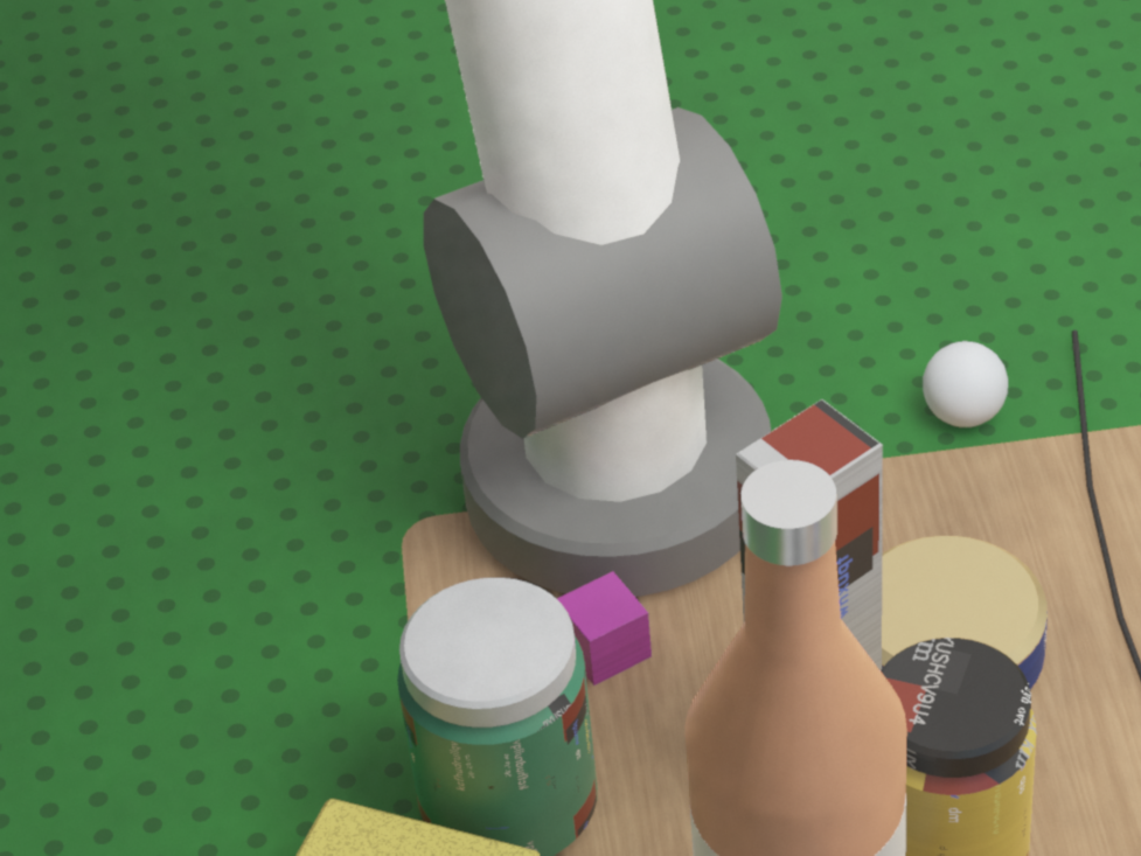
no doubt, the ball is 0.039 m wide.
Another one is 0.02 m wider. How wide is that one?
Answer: 0.059 m
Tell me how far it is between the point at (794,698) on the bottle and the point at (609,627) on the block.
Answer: Around 0.298 m
